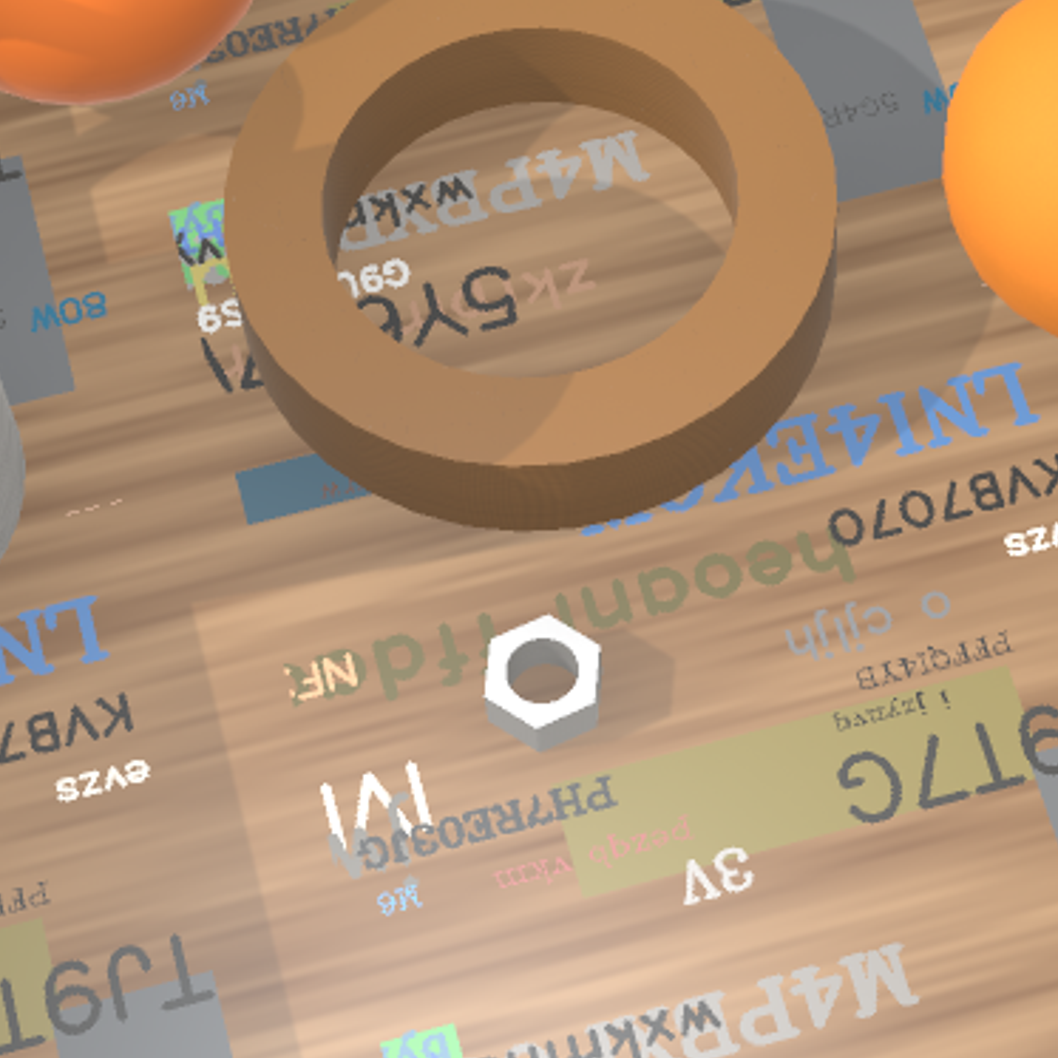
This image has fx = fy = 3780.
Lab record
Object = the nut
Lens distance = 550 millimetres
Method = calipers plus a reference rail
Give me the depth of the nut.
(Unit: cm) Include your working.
Distance ≈ 55.0 cm, as given
No estimate is needed, so the answer is 55.0 cm.
